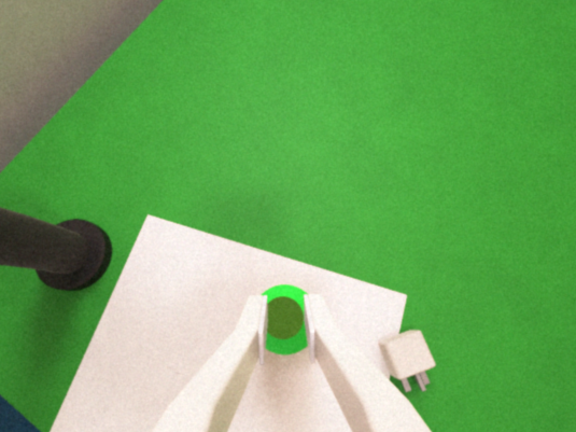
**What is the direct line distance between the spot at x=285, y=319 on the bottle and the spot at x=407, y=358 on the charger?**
About 18.7 centimetres

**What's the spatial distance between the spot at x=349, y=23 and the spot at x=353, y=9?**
About 3 centimetres

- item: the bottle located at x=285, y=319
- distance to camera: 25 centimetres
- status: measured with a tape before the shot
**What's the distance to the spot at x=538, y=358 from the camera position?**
About 39.9 centimetres

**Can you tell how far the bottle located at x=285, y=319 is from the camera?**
25 centimetres

